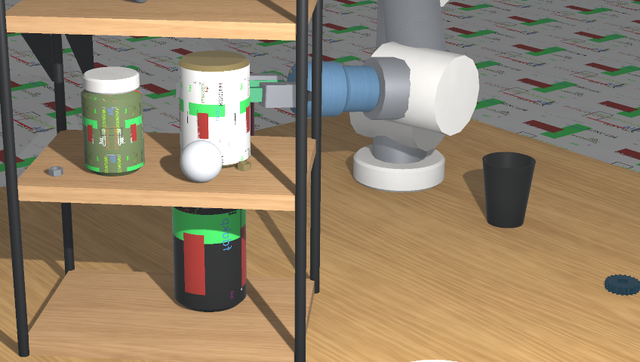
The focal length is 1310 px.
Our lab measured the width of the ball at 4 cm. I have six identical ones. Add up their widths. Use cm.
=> It works out to 24 cm.
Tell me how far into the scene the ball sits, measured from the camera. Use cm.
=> That's 123 cm.
